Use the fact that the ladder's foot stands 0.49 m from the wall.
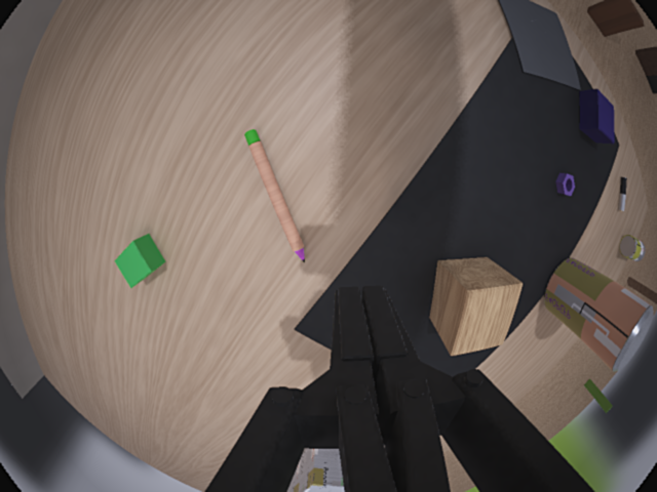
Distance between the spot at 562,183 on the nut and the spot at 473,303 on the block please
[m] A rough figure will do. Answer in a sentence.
That's roughly 0.15 m.
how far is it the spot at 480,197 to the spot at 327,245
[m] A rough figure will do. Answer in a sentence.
I'd say 0.13 m.
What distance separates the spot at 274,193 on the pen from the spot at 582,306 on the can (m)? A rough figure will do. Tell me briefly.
Close to 0.28 m.
